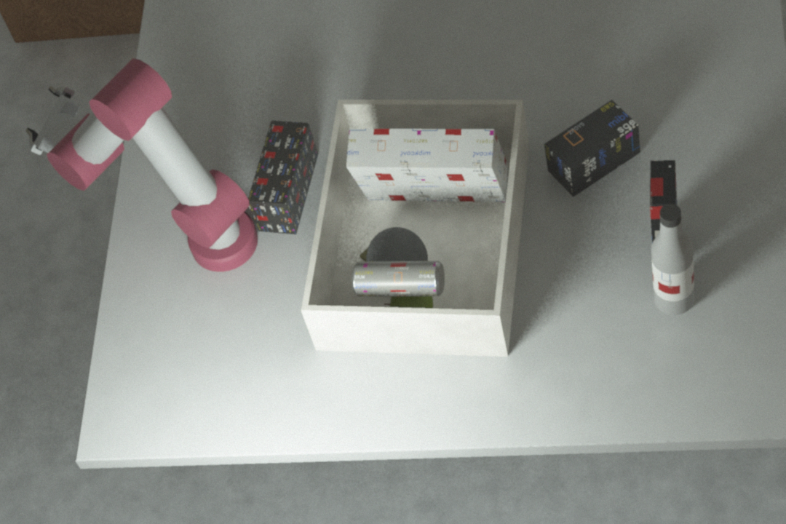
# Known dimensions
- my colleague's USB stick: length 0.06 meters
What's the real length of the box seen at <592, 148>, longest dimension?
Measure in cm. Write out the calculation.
Depth ≈ 283.2 cm
Edges: (552, 174), (634, 120)
Size in pixels = √((634 - 552)² + (174 - 120)²) = 98 px
Focal length ≈ 1790 px
True size = depth · size in pixels / focal length = 283.2 · 98 / 1790 = 15.5 cm
